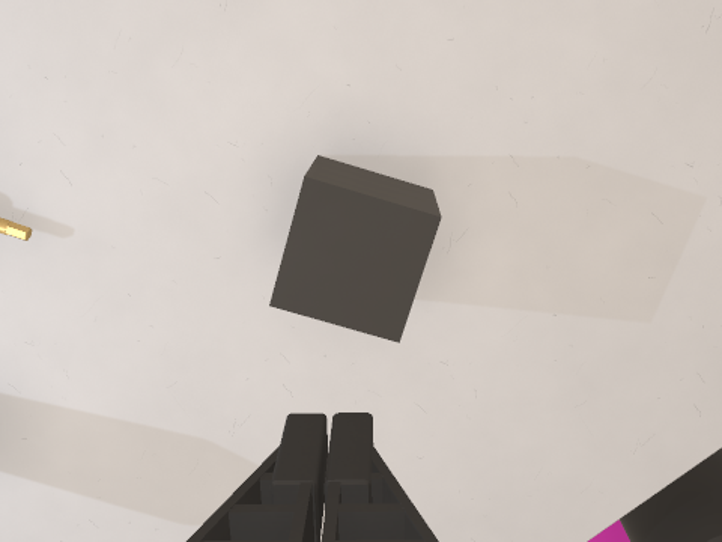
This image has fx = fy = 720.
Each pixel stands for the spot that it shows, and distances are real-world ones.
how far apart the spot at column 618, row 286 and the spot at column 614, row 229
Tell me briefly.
Straight line: 31 mm.
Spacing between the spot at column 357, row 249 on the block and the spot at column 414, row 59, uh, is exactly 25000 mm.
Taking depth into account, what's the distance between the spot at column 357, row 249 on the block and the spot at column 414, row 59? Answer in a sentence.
25000 mm can't be right. It looks like about 101 mm.
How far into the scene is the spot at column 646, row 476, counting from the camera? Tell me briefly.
Looks like 404 mm.
